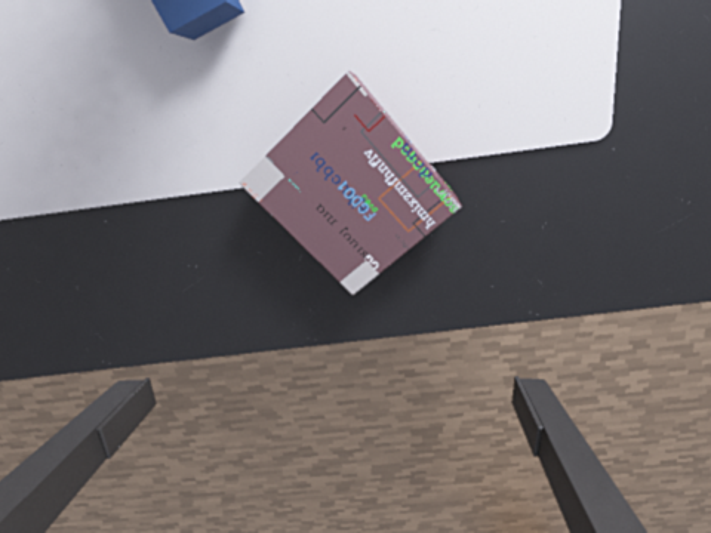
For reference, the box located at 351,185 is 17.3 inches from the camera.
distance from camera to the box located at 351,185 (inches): 17.3
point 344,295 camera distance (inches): 22.5
